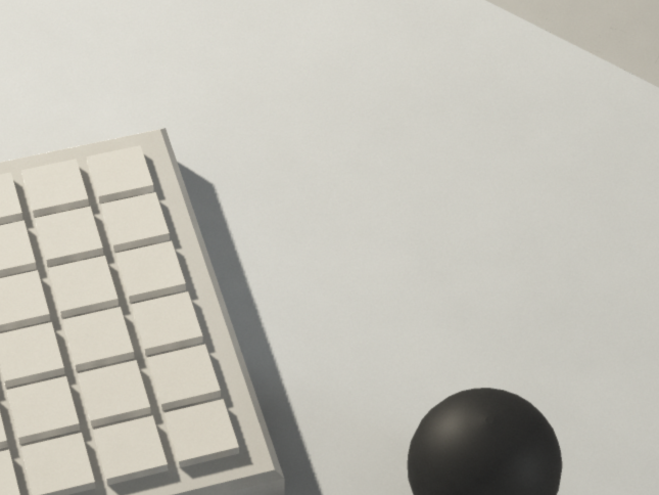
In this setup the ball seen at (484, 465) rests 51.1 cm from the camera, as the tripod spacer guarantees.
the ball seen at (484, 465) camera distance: 51.1 cm
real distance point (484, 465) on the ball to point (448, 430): 1.4 cm
